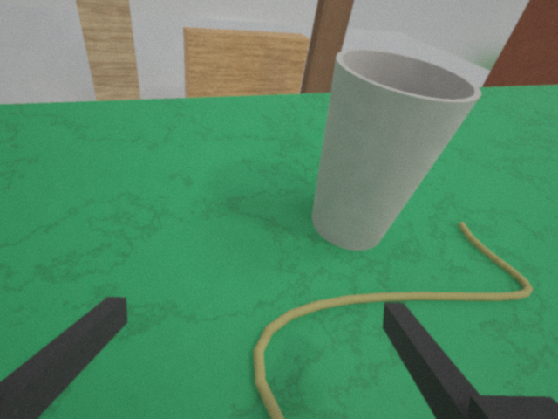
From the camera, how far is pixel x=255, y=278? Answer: Roughly 191 mm.
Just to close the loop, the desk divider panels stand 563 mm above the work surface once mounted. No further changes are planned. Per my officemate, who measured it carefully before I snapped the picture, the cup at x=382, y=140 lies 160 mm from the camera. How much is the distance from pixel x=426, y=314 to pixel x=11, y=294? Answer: I get 219 mm.
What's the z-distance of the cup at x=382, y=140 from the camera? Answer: You said it's 160 mm.
